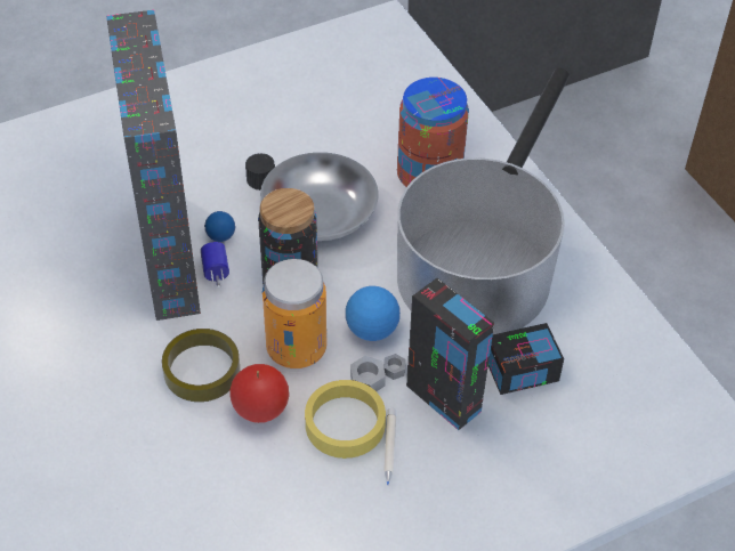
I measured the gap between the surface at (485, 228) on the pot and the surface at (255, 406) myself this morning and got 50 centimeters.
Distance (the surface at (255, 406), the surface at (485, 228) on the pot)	50 centimeters.
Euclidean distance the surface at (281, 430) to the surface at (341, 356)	15 centimeters.
